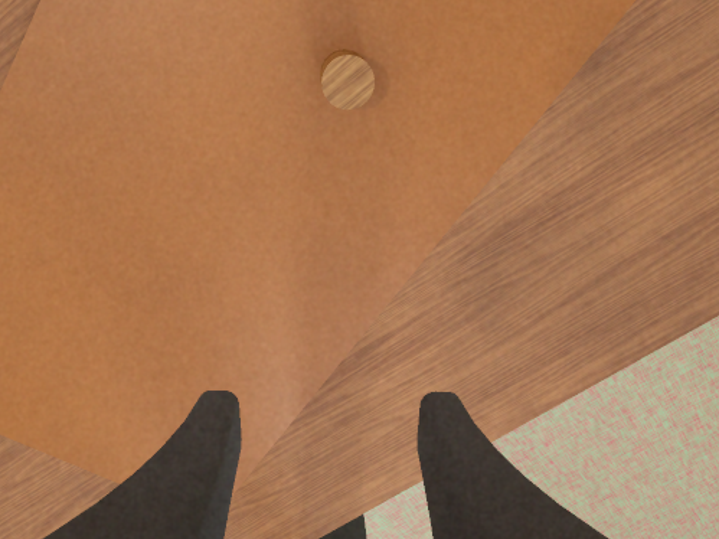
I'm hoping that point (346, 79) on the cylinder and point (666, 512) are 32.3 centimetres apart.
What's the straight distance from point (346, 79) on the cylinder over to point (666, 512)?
158.9 centimetres
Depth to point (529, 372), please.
38.7 centimetres
